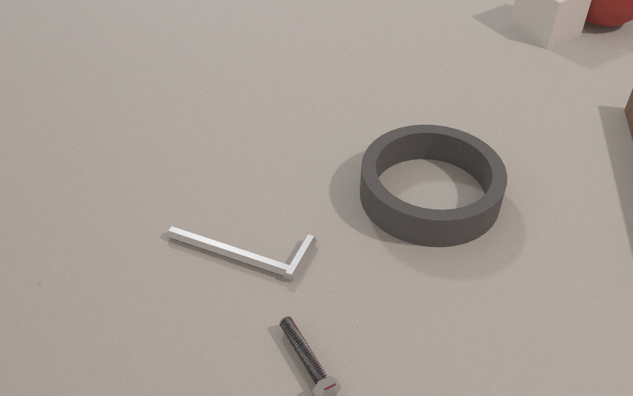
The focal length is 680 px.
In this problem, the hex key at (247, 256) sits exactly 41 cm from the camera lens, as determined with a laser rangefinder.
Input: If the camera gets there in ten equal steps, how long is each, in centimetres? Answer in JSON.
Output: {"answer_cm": 4.1}
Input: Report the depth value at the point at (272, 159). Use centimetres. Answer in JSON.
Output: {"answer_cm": 48.7}
